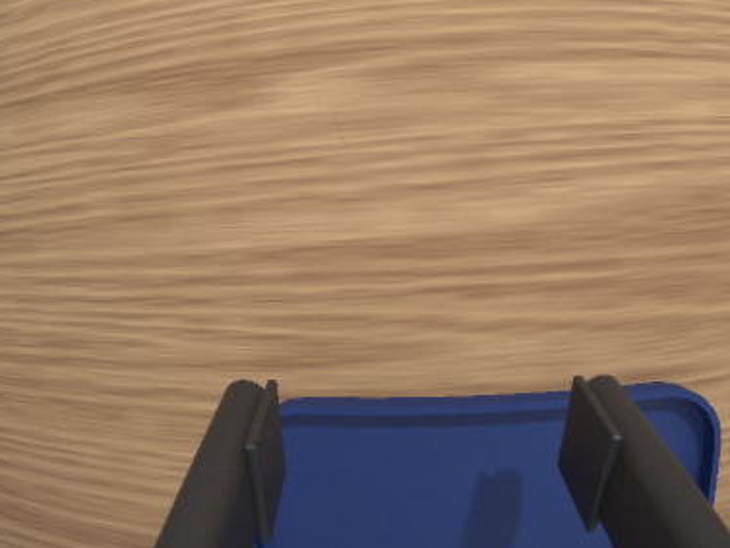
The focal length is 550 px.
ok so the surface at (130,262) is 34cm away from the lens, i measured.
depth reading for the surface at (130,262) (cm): 34
